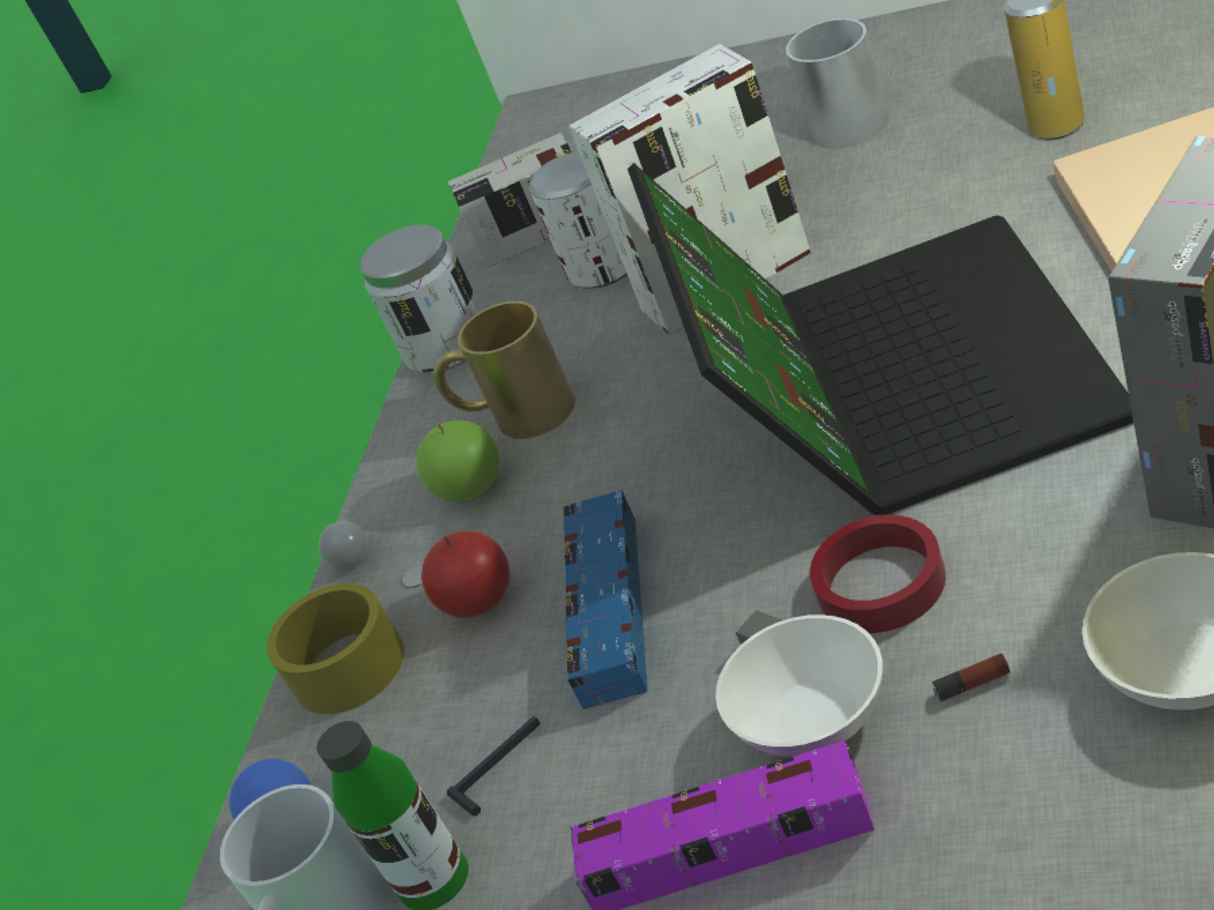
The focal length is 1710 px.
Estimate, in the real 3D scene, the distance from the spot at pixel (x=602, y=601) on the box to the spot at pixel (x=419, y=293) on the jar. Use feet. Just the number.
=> 1.4
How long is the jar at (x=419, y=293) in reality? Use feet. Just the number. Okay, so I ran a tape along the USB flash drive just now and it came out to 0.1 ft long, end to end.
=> 0.4
